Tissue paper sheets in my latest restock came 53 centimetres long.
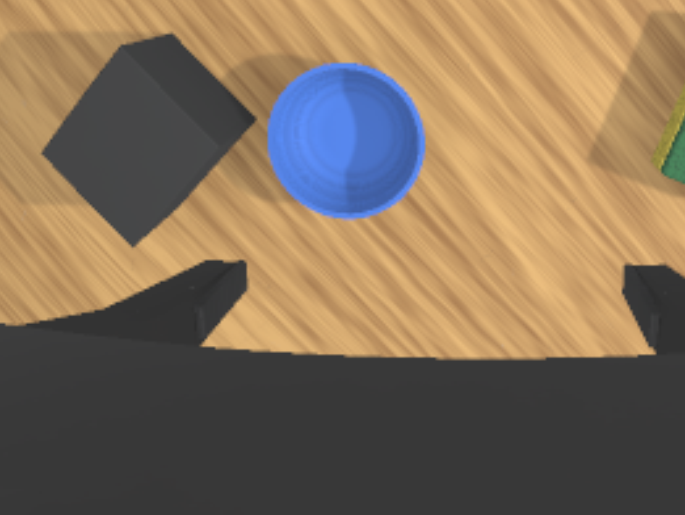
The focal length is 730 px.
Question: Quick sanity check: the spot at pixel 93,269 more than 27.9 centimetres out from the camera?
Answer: yes

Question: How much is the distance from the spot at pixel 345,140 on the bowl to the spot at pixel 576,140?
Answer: roughly 12.3 centimetres

